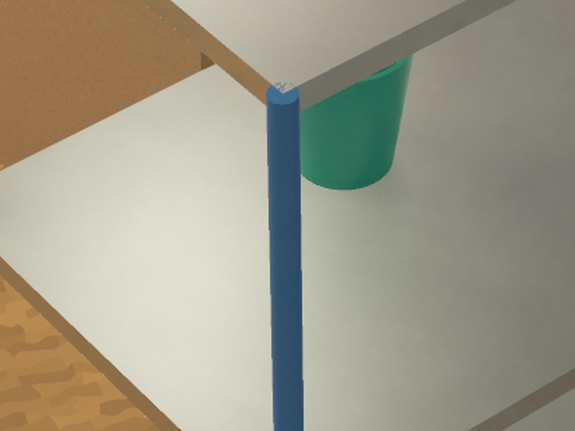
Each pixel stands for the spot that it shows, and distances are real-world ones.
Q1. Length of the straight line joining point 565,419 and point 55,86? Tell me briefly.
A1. roughly 0.37 m

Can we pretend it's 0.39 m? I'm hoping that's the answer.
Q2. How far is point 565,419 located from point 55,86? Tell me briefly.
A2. Approximately 0.37 m.

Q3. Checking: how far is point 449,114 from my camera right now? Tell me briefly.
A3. 1.66 m, roughly.

